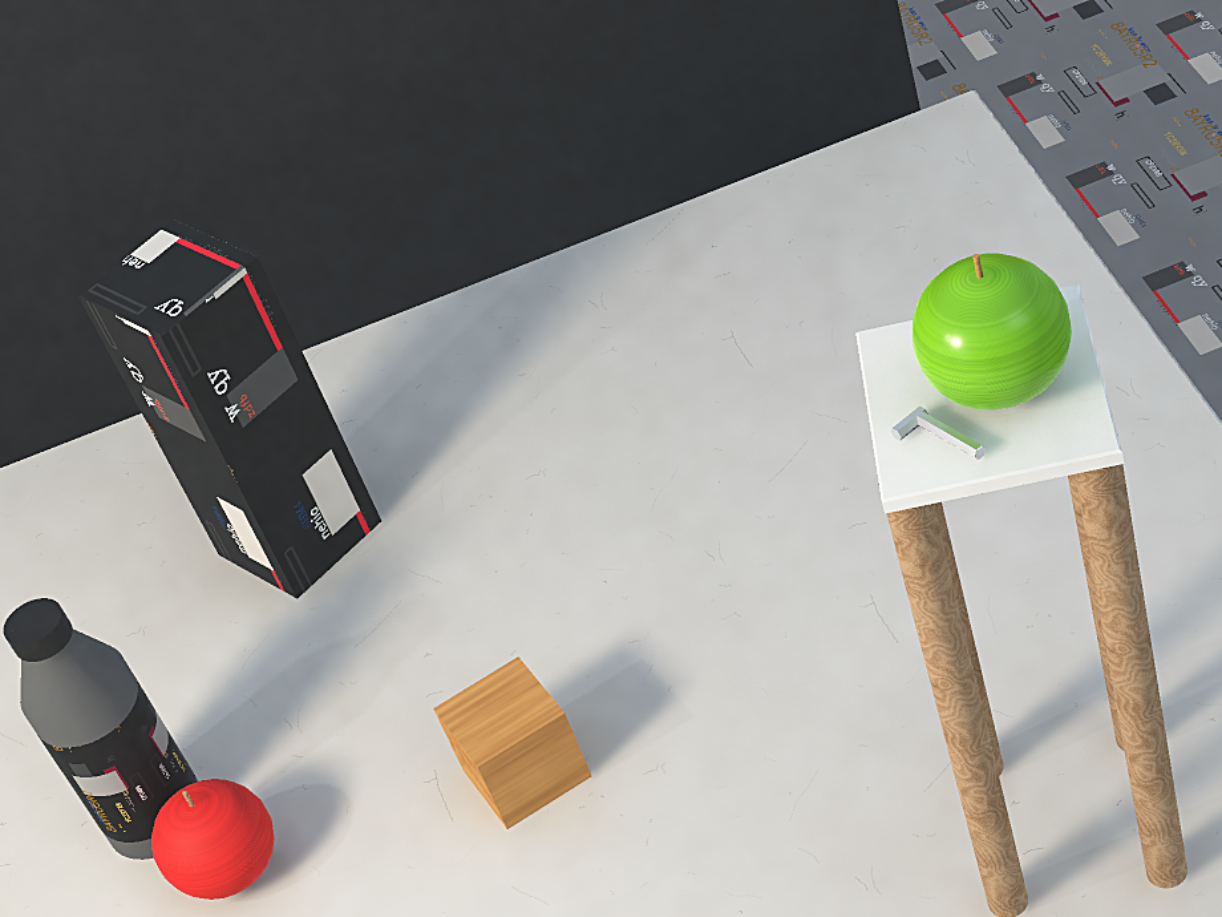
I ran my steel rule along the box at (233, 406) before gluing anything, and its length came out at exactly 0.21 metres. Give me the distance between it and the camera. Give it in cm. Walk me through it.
Physical span = 21.0 cm (as stated)
Opposite edges: (148, 241), (327, 570)
Span in pixels = √((327 - 148)² + (570 - 241)²) = 375 px
Focal length ≈ 2460 px
Distance = focal length · physical span / span in pixels = 2460 · 21.0 / 375 = 137.8 cm
